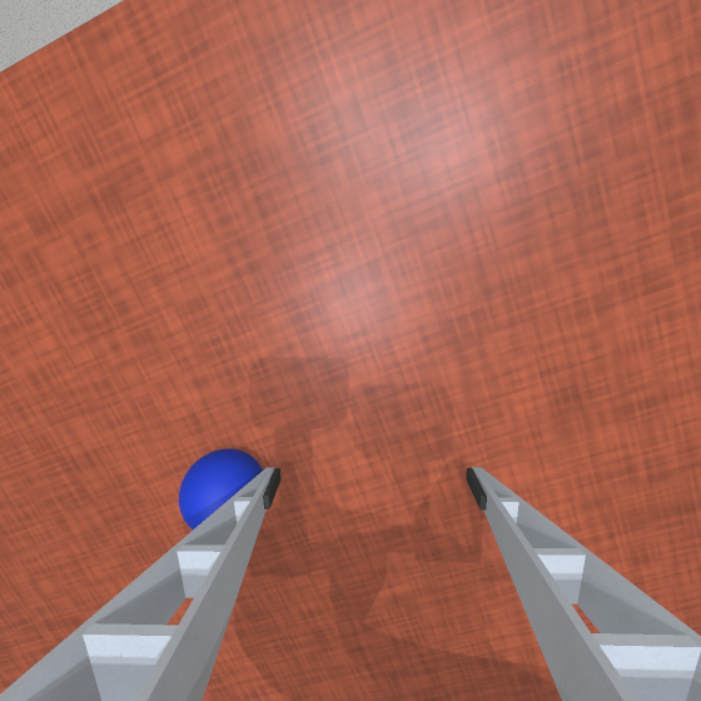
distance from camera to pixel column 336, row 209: 4.7 in
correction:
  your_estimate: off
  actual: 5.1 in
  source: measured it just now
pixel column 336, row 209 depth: 5.1 in
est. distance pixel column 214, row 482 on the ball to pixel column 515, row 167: 6.2 in
